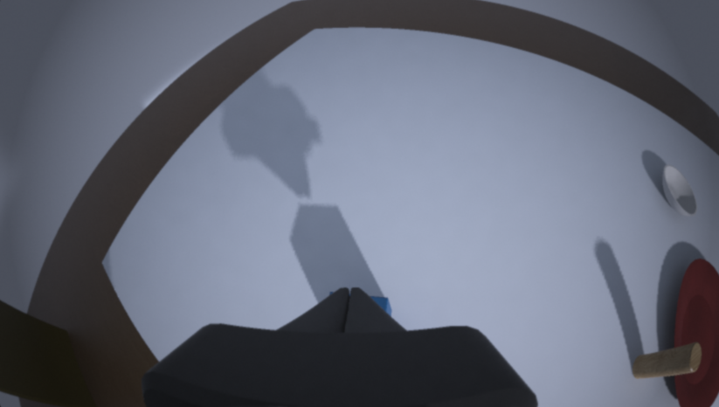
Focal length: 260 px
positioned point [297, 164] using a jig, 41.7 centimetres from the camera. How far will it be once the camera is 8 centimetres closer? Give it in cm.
That would be 33.7 centimetres.
